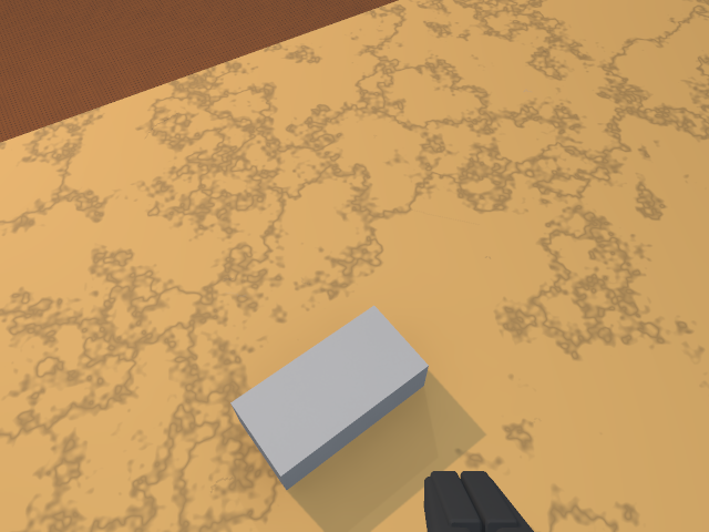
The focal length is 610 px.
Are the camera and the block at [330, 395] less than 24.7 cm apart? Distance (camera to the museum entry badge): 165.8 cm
yes
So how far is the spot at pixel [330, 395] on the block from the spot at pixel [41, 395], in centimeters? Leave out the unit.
9.8
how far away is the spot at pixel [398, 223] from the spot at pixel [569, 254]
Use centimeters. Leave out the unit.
6.6
